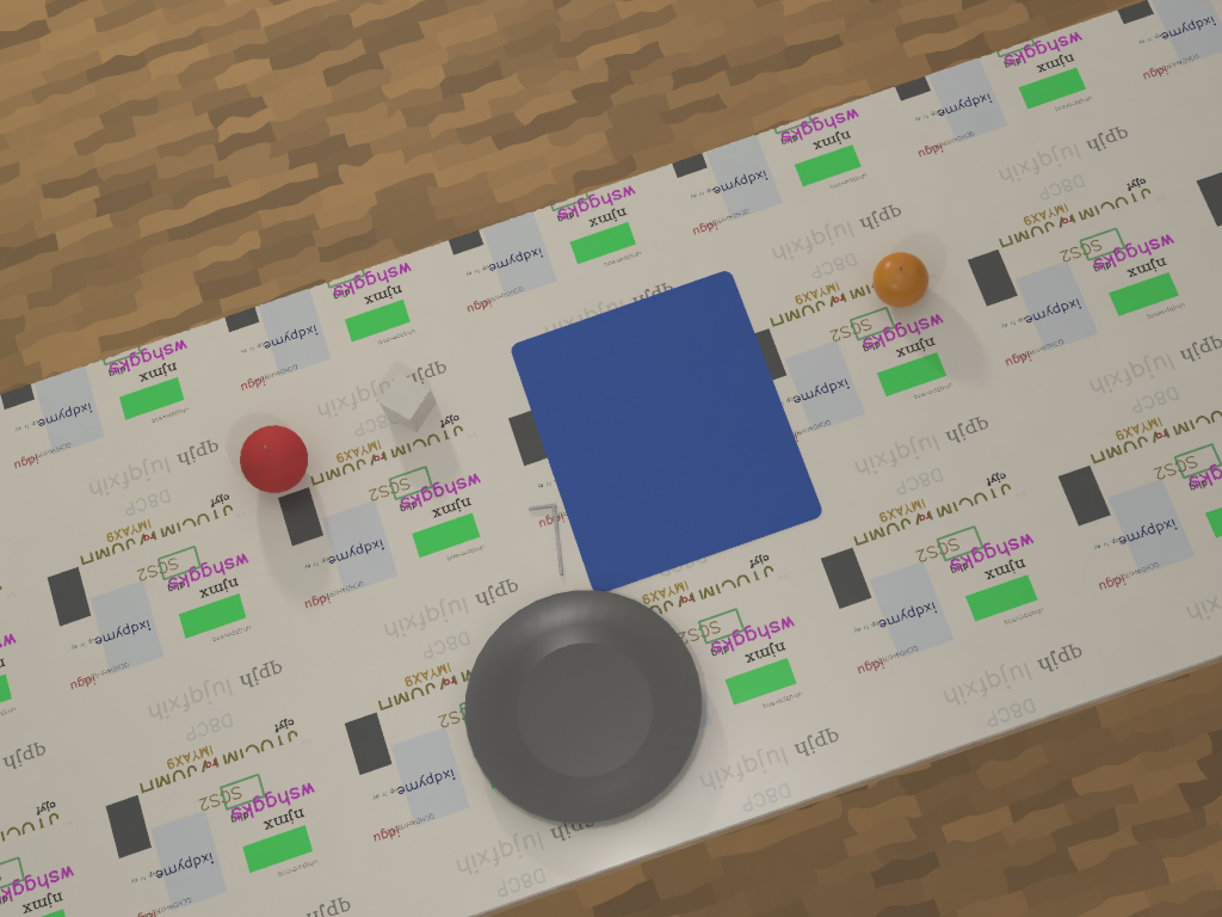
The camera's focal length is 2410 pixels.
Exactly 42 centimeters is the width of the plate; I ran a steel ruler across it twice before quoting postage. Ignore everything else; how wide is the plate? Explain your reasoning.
Physical size ~ 42.0 cm (your figure)
Answer: 42.0 cm
